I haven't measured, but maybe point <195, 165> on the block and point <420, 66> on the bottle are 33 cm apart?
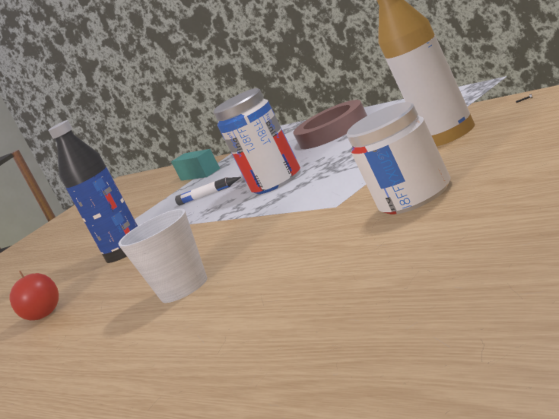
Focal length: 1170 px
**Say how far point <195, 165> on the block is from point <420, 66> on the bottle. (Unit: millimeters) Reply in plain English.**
I'd say 569 mm.

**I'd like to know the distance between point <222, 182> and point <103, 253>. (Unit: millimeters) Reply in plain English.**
The distance is about 207 mm.

